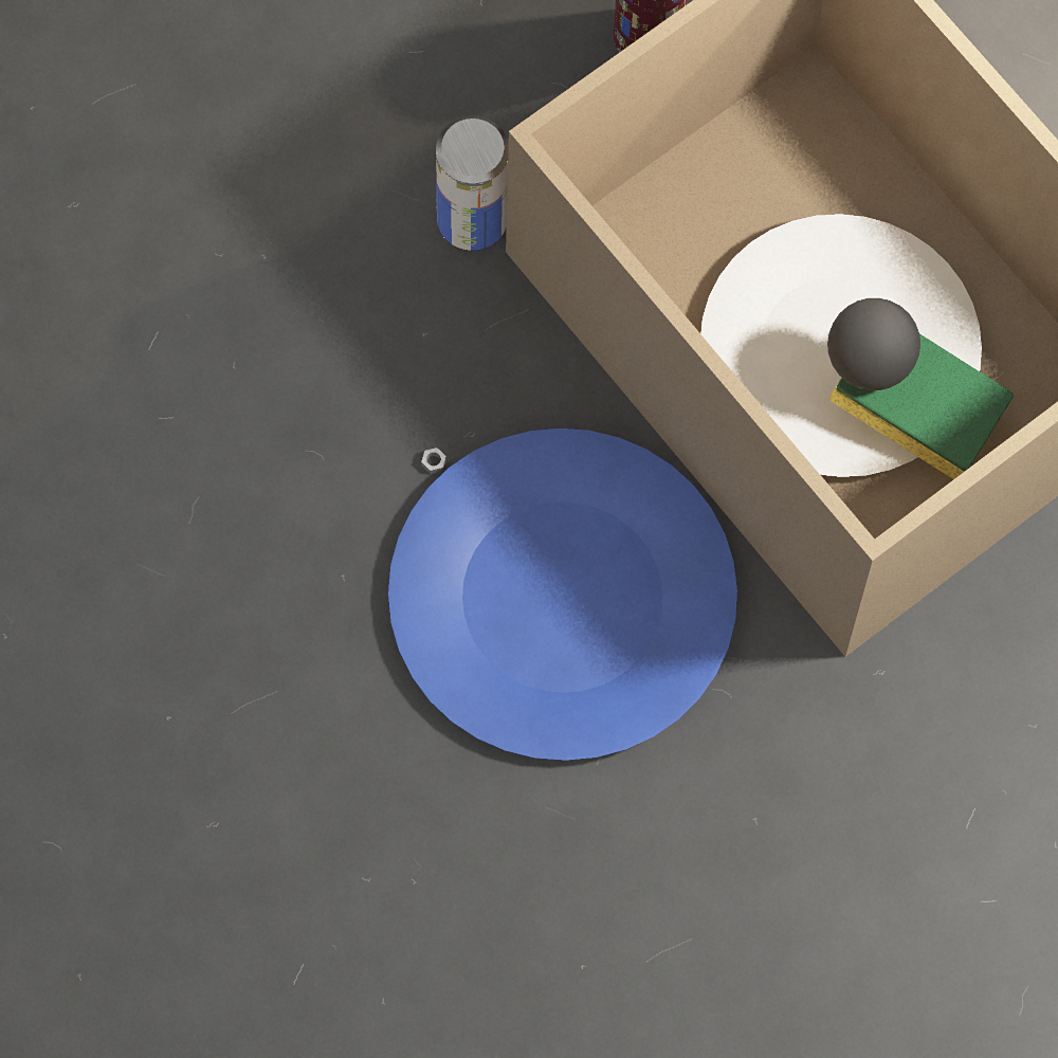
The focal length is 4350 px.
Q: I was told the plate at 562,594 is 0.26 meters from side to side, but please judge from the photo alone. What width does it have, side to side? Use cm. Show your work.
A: Distance ≈ 315.0 cm
Edges: (395, 552), (730, 636)
Size in pixels = √((730 − 395)² + (636 − 552)²) = 345 px
Real size = distance × size in pixels ÷ focal length = 315.0 × 345 ÷ 4350 = 25.0 cm
